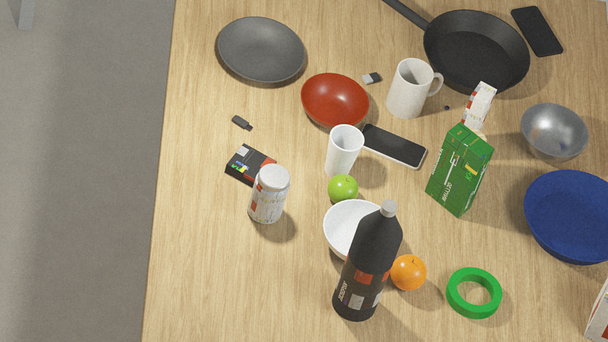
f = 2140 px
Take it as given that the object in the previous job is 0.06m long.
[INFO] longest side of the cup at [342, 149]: 0.1m
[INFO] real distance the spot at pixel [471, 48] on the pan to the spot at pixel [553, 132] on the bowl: 0.28m
